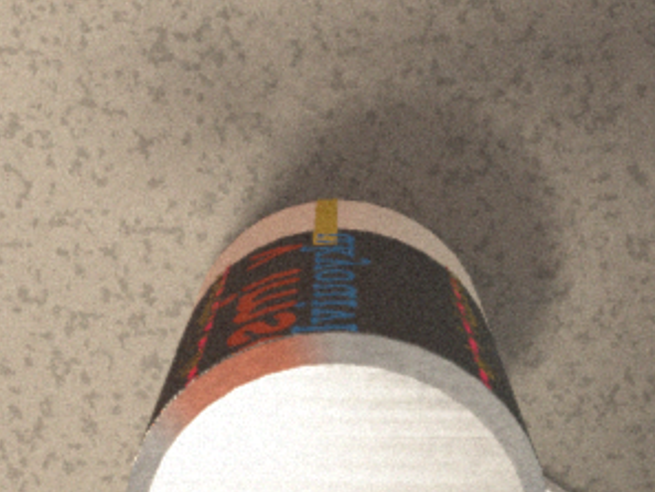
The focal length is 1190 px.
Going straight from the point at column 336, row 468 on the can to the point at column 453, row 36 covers 0.128 m.
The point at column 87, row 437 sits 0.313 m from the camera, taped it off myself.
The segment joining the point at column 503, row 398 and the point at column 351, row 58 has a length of 0.115 m.
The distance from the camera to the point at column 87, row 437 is 0.313 m.
